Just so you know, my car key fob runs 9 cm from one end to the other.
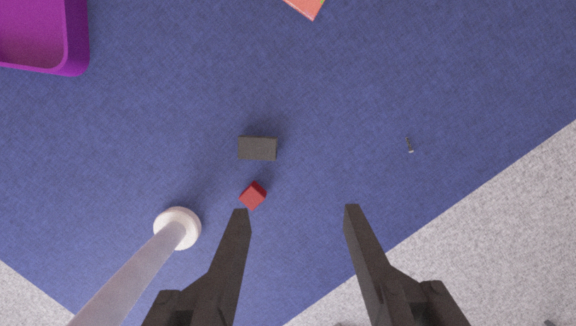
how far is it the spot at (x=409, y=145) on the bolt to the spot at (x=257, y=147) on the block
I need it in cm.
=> 28.8
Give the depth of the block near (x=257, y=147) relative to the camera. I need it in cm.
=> 37.9
